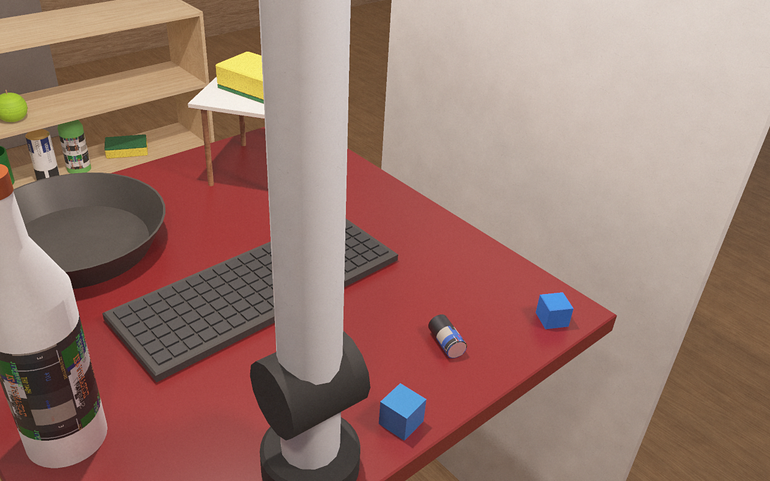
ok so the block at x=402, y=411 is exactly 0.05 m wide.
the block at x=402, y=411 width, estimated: 0.05 m
